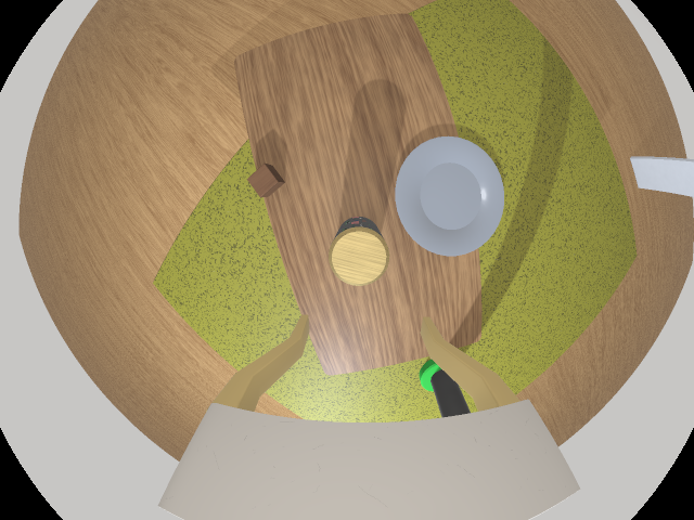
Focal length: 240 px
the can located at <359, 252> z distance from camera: 25.1 centimeters.
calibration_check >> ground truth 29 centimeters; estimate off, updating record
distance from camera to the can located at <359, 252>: 29 centimeters.
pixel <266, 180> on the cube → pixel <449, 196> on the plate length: 31.9 centimeters.
